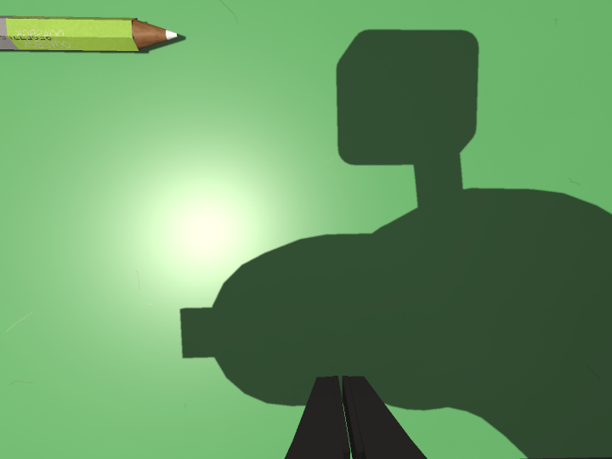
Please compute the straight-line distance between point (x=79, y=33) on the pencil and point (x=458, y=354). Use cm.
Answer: It's about 15.6 cm.
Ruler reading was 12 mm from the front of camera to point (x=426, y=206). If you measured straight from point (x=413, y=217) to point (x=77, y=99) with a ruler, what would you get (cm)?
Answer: Looks like 11.3 cm.
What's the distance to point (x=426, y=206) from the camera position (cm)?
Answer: 12 mm can't be right. It looks like about 12 cm.
